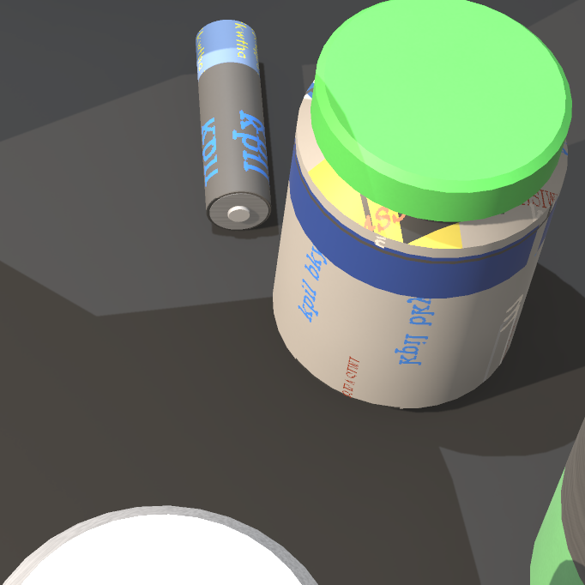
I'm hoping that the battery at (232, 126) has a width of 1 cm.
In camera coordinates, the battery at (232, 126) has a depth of 54 cm.
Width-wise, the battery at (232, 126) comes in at 2 cm.
